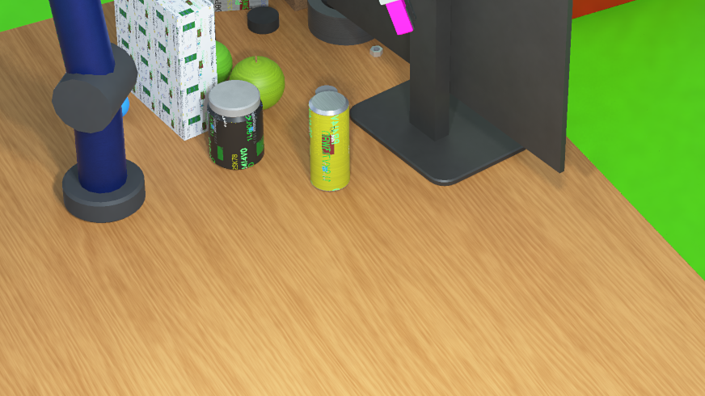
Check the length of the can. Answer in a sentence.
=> It's 0.14 m long.
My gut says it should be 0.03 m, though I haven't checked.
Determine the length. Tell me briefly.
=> Around 0.14 m long.
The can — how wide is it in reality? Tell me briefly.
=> 0.05 m wide.
